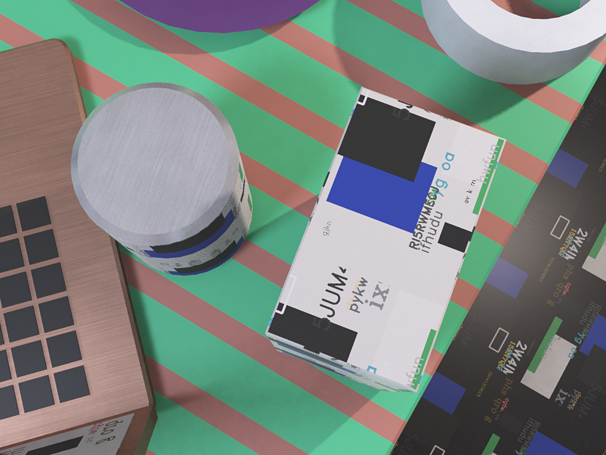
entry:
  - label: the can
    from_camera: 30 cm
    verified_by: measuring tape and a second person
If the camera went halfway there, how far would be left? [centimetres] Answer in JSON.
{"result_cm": 15}
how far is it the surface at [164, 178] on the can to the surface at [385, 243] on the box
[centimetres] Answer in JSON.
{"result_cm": 8.7}
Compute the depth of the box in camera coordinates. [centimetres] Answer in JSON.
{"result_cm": 26.1}
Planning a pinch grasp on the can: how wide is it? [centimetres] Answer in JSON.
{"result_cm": 5.9}
